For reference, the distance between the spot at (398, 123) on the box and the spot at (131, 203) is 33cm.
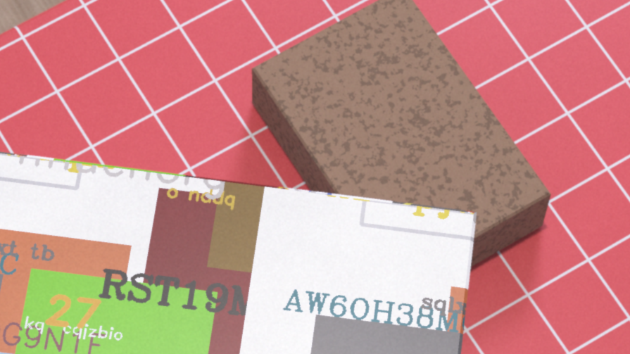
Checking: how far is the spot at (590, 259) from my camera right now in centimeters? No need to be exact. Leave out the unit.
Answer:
116
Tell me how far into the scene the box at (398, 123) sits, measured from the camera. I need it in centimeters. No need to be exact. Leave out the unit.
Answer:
114
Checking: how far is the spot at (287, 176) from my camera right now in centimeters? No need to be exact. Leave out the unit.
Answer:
117
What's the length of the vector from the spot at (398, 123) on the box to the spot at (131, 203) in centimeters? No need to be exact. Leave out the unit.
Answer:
33
